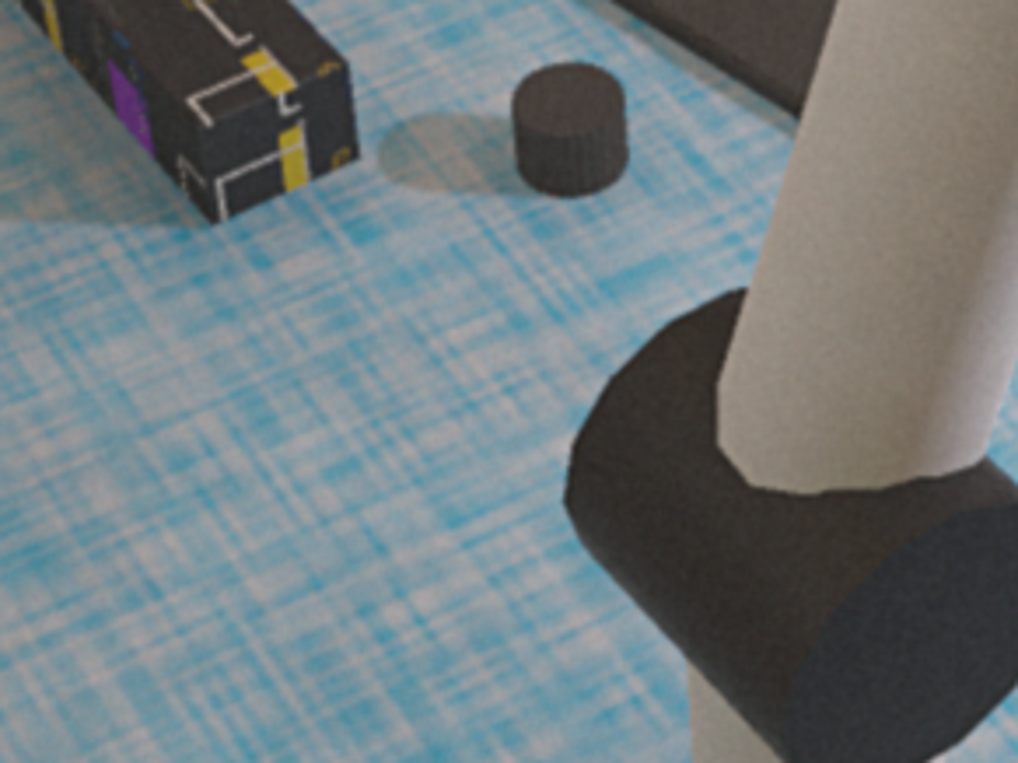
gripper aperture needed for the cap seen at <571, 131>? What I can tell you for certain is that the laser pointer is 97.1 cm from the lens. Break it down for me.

Depth ≈ 102.1 cm
Edges: (516, 134), (624, 125)
Apparent size = sqrt((624 - 516)^2 + (134 - 125)^2) = 108 px
Focal length ≈ 3980 px
Actual size = depth * apparent size / focal length = 102.1 * 108 / 3980 = 2.8 cm
